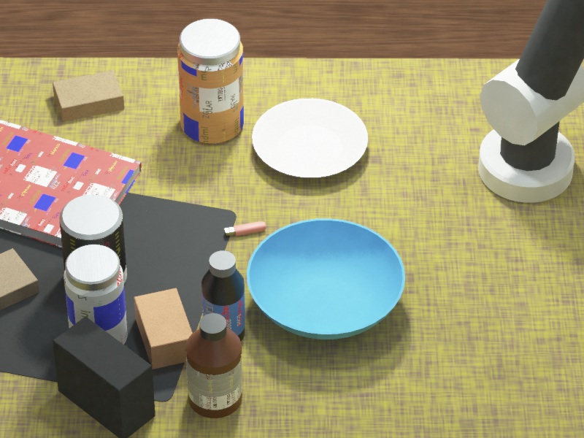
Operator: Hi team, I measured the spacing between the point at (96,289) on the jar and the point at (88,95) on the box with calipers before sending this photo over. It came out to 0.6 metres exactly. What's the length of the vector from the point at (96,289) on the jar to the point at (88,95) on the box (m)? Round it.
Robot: 0.6
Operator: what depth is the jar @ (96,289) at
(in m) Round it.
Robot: 3.2
